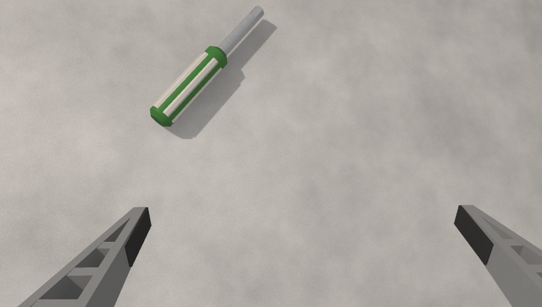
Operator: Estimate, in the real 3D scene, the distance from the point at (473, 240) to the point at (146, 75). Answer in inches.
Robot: 8.8
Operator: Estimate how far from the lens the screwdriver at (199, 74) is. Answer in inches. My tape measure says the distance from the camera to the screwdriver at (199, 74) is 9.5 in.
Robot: 9.5
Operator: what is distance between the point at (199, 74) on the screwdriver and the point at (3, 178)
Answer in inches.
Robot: 5.4
